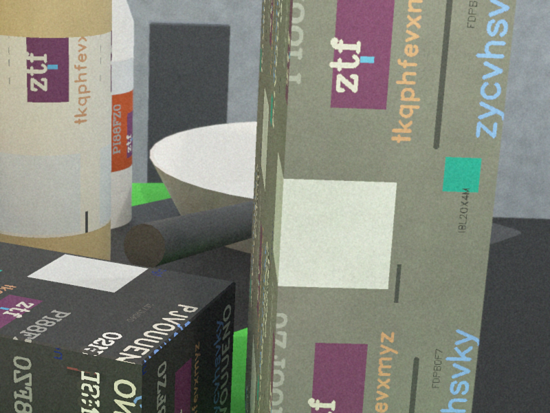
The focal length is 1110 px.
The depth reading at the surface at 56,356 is 0.42m.
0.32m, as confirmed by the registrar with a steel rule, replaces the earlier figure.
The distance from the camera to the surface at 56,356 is 0.32m.
